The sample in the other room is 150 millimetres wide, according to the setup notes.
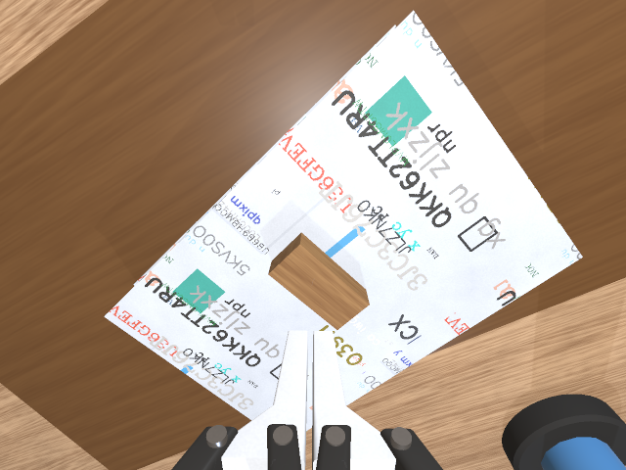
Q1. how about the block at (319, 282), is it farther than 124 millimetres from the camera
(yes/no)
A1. Yes

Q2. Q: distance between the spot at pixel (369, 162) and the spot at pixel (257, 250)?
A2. 71 millimetres

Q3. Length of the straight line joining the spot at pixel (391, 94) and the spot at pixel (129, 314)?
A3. 179 millimetres

